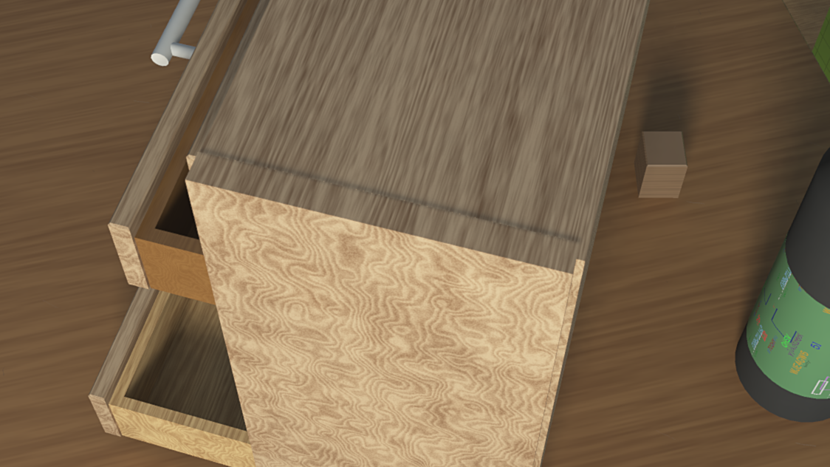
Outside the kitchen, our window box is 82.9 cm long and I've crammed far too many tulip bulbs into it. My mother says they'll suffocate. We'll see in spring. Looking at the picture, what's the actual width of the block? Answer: 4.4 cm
